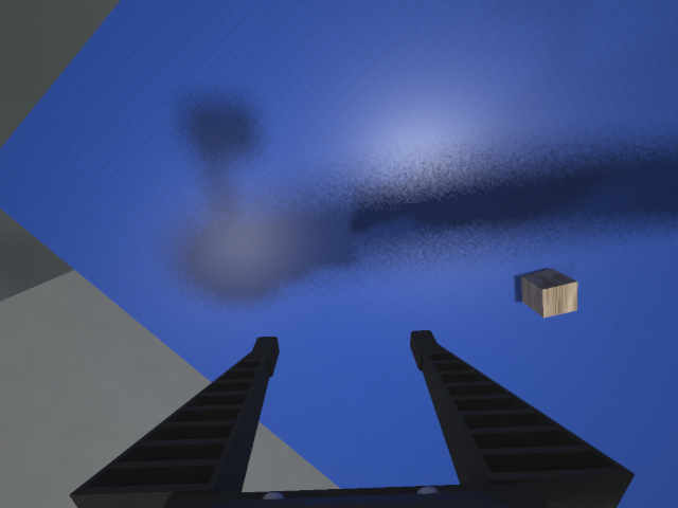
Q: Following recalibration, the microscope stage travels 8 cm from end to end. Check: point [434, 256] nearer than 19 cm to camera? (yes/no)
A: no
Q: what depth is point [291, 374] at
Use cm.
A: 28 cm
